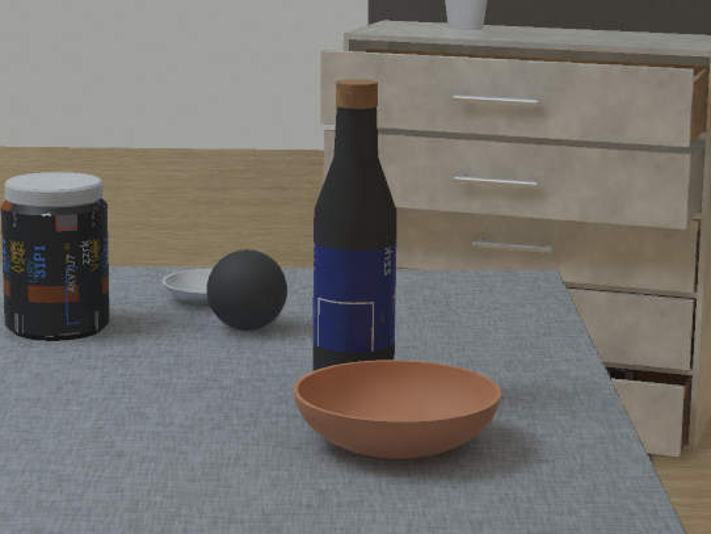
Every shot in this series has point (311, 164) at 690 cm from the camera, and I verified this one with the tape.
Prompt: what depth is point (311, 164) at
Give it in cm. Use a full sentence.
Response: Along the camera's viewing axis, point (311, 164) is 690 cm out.

